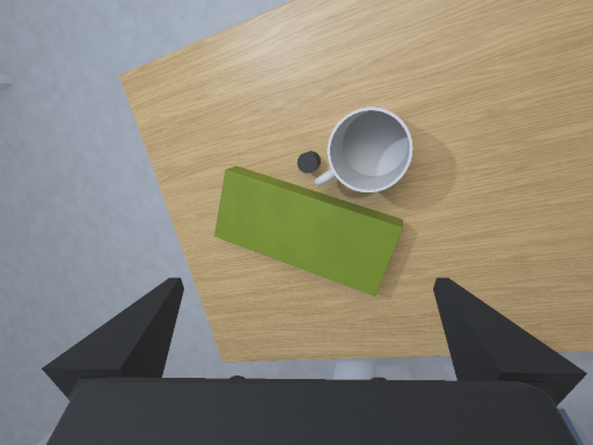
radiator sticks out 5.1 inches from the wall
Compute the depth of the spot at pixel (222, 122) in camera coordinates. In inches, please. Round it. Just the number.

20

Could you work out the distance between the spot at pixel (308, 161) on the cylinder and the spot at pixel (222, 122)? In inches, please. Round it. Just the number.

6

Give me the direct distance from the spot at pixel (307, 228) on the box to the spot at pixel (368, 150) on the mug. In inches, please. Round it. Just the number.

5

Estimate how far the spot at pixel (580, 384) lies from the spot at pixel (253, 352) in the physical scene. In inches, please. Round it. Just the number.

48

